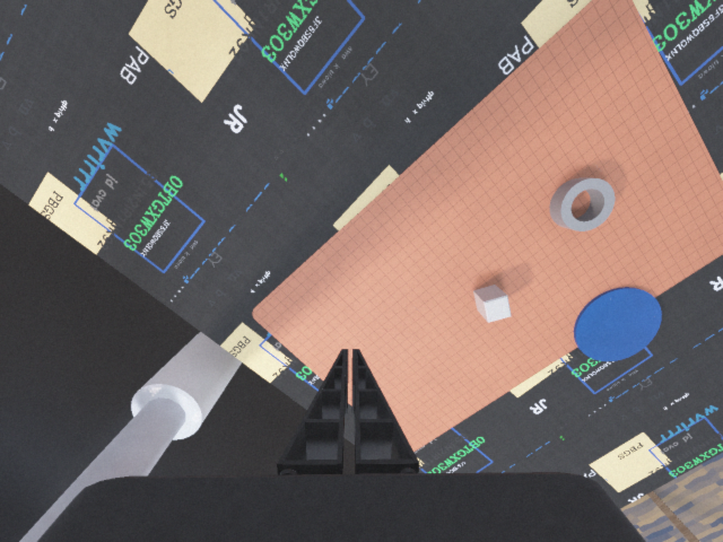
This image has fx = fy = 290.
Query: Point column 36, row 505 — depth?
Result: 32.7 centimeters from the camera.
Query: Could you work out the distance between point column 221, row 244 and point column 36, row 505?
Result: I get 36 centimeters.
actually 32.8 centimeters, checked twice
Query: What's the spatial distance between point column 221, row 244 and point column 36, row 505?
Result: 32.8 centimeters
